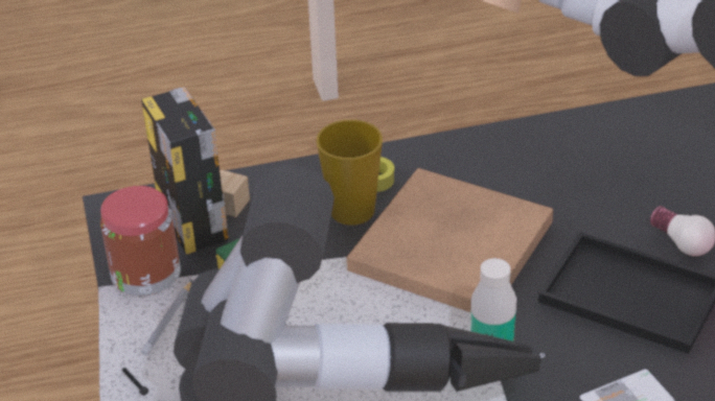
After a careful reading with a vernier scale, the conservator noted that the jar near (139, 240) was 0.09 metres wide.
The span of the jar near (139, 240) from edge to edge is 0.09 metres.
